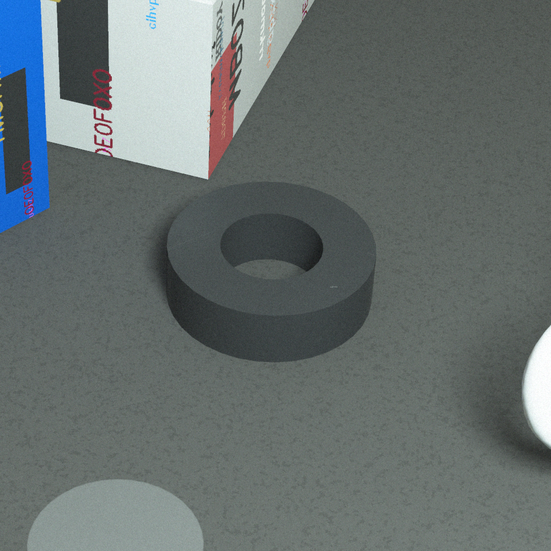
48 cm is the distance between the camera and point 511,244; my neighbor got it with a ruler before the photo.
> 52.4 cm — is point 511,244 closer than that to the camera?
Yes
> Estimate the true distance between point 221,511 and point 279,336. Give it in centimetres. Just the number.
5.1
